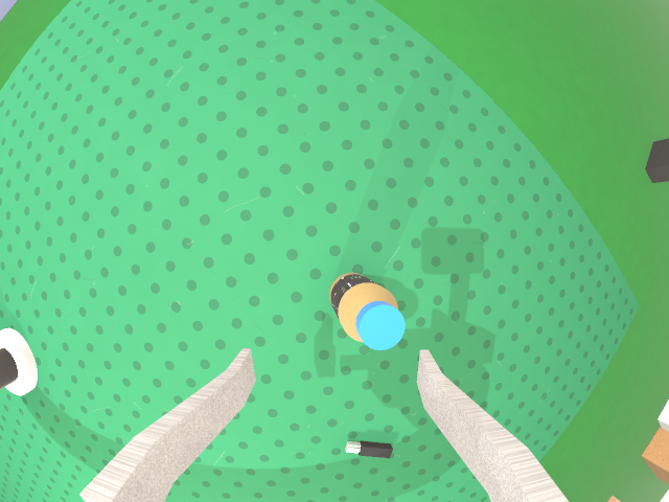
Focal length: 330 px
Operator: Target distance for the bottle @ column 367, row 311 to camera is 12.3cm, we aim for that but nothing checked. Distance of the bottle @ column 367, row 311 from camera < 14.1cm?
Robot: no
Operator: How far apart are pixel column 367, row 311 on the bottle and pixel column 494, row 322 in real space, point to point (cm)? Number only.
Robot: 22.3
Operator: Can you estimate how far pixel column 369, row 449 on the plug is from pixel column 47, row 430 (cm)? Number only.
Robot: 44.5
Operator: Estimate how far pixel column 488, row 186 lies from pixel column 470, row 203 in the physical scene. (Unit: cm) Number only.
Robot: 3.2
